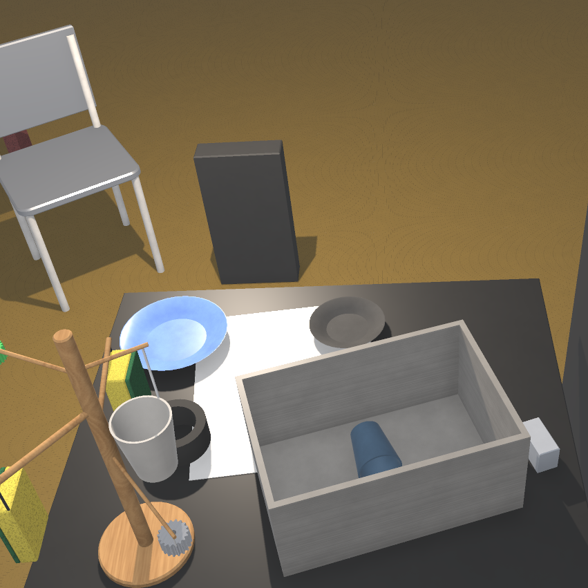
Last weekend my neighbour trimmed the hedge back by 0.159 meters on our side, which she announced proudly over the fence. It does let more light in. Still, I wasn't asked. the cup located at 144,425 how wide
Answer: About 0.073 meters.
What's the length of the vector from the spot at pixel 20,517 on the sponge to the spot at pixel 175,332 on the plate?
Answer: Somewhere around 0.642 meters.
